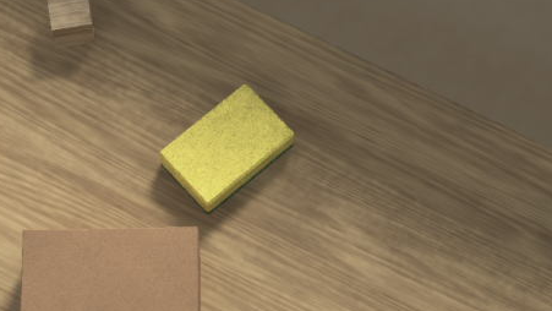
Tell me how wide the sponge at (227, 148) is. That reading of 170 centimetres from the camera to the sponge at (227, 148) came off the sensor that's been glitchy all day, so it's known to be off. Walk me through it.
Distance from the camera ~ 135.5 cm
Edge pixels: (202, 118), (251, 178)
Size in pixels = sqrt((251 - 202)**2 + (178 - 118)**2) = 77 px
Focal length ~ 1630 px
Physical size = distance from the camera * size in pixels / focal length = 135.5 * 77 / 1630 = 6.4 cm
